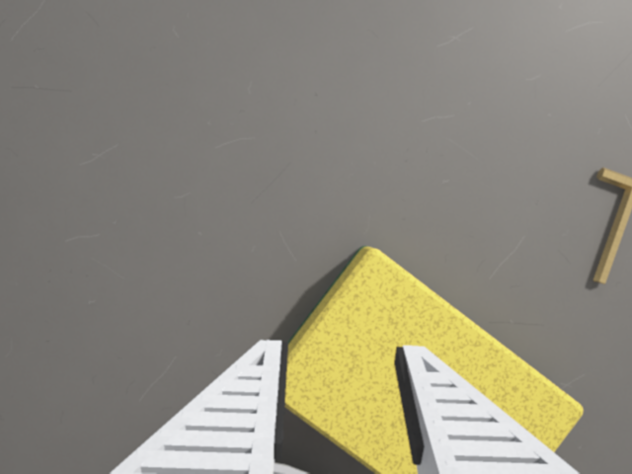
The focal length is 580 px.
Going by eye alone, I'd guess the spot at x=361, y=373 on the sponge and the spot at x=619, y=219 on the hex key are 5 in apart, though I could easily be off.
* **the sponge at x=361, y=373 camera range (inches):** 9.2
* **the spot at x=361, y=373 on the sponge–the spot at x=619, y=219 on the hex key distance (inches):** 5.4
